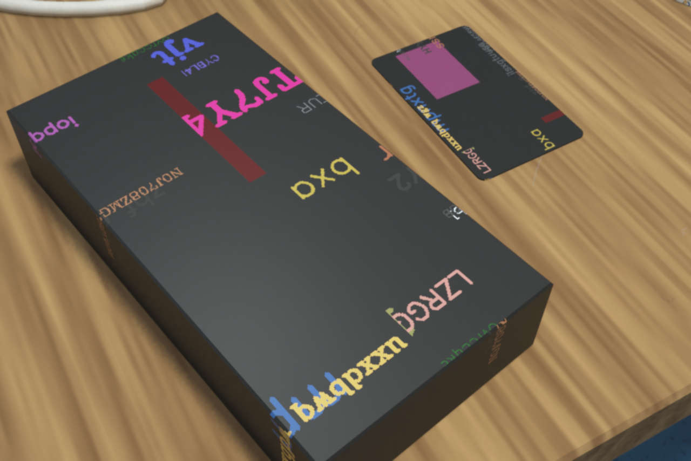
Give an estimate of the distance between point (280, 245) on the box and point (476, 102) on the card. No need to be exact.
I'd say 14cm.
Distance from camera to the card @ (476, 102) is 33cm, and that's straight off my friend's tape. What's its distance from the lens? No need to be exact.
The camera is 33cm from the card @ (476, 102).
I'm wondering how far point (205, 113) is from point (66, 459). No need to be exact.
Straight line: 12cm.
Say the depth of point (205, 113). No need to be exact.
The camera is 28cm from point (205, 113).
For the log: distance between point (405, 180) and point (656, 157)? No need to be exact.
I get 11cm.
